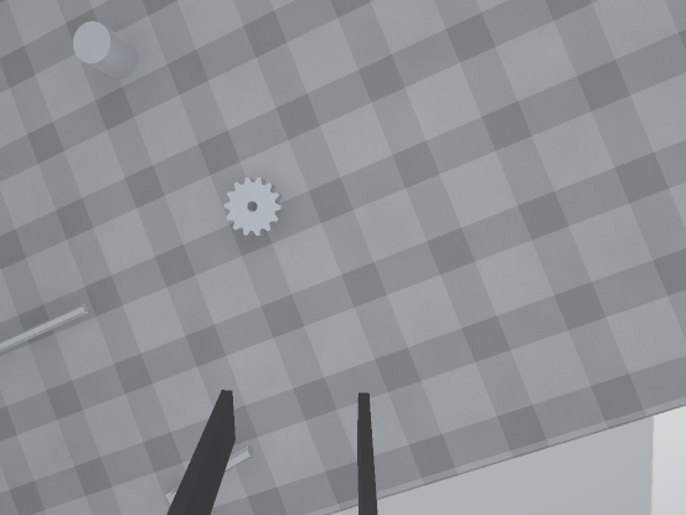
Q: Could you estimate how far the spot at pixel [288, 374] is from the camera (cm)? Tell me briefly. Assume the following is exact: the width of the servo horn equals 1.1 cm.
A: Somewhere near 27.1 cm.
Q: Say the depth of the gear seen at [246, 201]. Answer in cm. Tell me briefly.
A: Depth: 26.3 cm.
